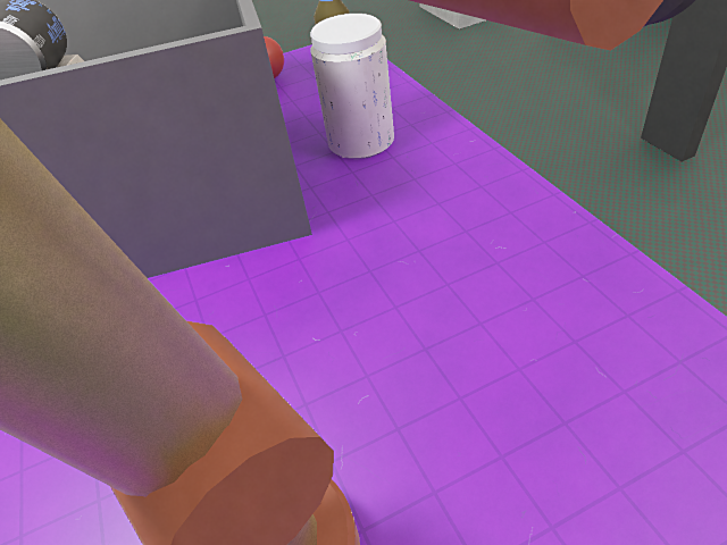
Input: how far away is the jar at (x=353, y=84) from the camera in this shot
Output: 610 millimeters
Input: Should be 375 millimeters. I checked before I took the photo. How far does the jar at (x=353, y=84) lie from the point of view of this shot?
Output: 375 millimeters
